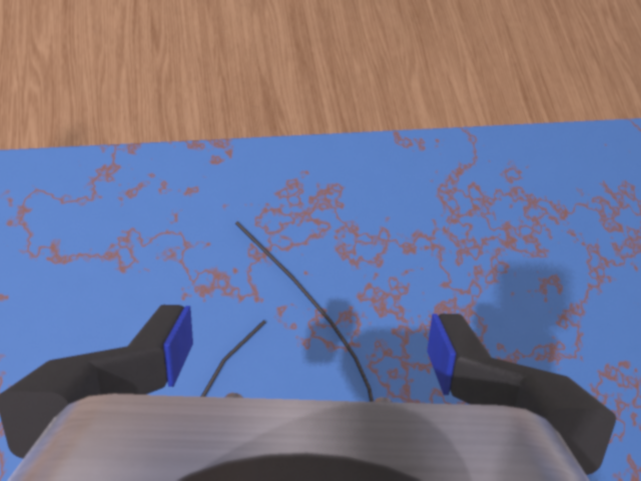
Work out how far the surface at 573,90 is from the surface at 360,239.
My estimate is 57.2 inches.
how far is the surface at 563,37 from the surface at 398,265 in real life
62 inches or so.
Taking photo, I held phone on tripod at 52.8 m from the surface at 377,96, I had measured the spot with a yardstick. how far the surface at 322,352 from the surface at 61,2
~53.4 inches
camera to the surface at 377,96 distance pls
That 52.8 m doesn't fit this picture. I'd estimate 52.8 inches.
